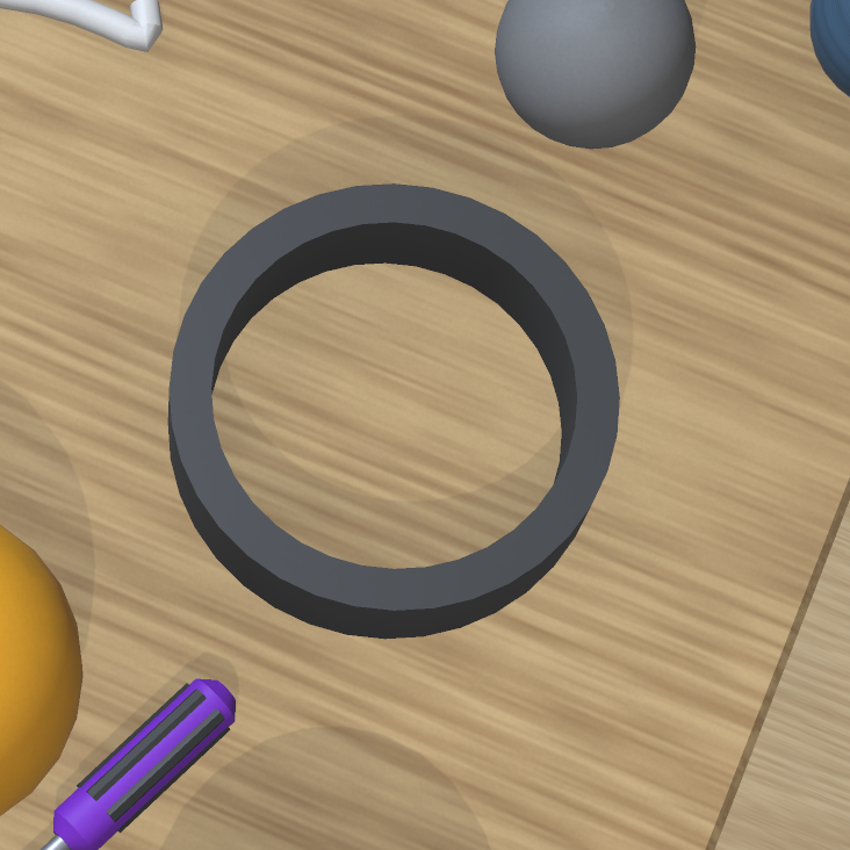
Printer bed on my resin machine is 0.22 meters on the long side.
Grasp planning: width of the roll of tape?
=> About 0.093 meters.
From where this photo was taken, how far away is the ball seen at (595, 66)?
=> About 0.63 meters.
